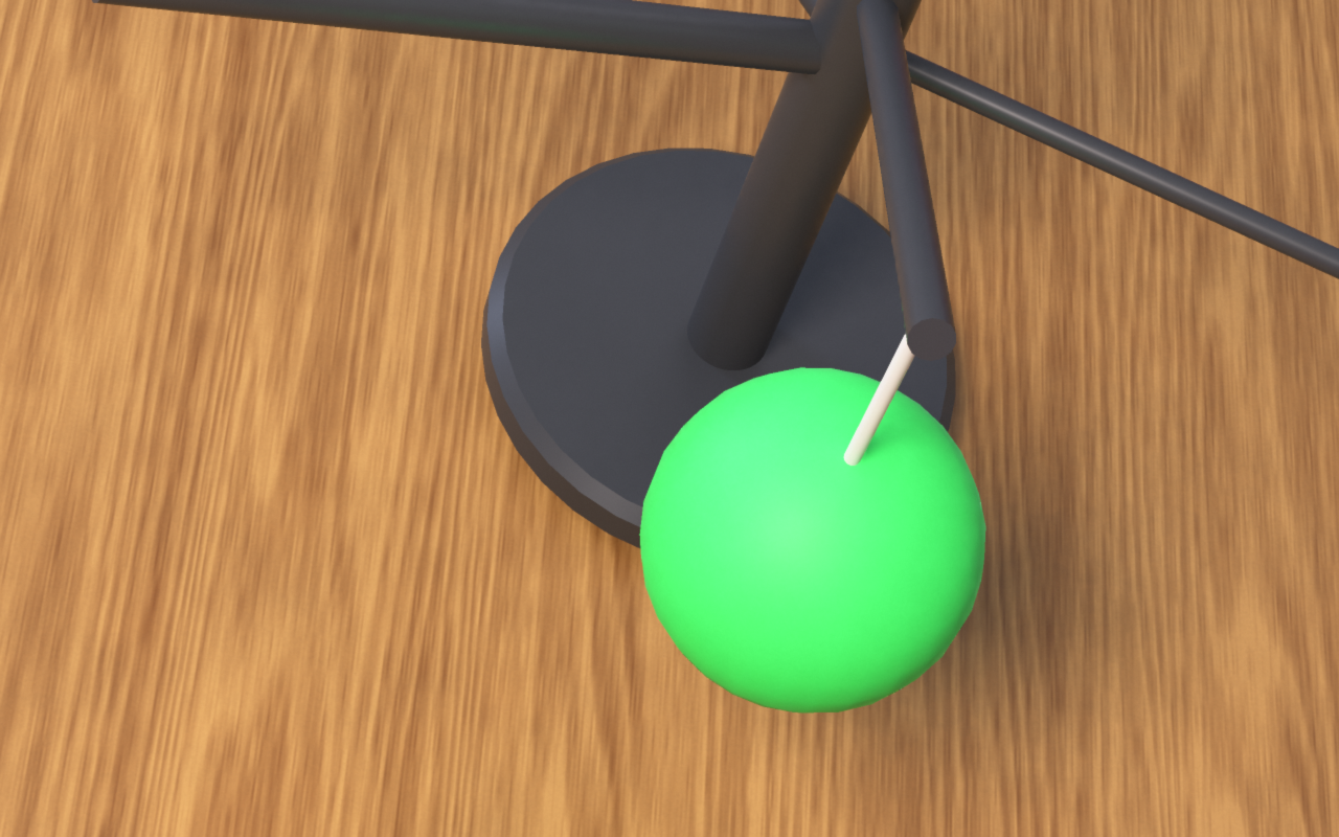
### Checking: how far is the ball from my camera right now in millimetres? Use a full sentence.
In camera coordinates, the ball has a depth of 550 millimeters.

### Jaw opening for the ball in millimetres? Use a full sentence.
The ball measures 61 millimeters across.

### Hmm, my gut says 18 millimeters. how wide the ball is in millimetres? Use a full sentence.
In reality, the ball is 61 millimeters wide.

